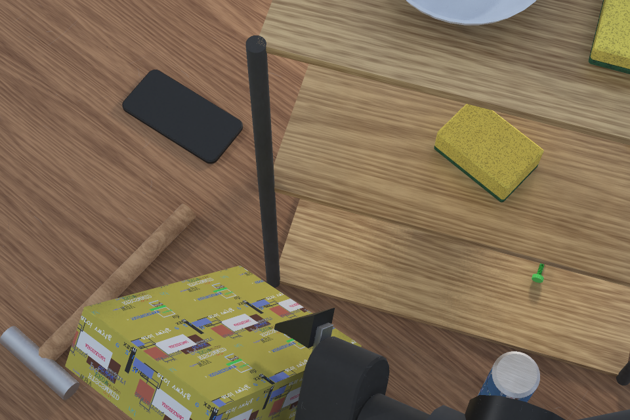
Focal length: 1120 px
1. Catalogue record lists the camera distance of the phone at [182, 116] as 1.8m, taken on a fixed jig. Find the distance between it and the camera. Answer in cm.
180cm
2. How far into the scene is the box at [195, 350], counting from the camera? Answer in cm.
approx. 112.7cm
